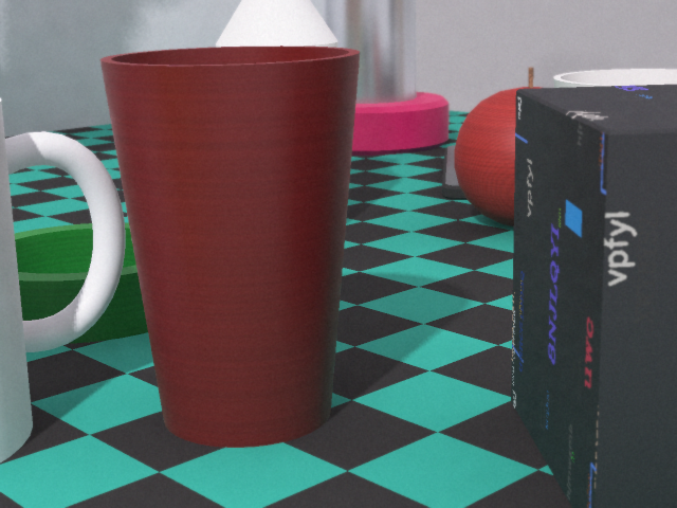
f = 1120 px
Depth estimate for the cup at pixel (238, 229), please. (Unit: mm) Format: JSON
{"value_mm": 296}
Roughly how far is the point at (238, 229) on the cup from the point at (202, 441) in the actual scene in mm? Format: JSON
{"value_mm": 66}
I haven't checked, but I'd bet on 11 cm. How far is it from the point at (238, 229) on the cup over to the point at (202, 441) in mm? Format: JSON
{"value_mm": 66}
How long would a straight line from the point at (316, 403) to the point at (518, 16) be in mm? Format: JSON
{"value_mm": 3615}
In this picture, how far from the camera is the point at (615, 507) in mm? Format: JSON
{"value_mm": 257}
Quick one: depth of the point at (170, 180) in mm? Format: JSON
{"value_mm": 294}
